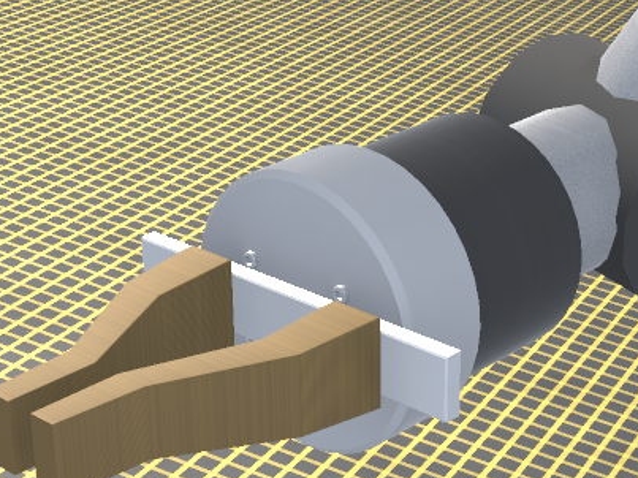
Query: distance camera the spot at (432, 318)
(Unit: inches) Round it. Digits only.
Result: 18
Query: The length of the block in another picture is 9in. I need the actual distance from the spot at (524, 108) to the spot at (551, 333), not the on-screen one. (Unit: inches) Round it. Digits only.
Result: 27
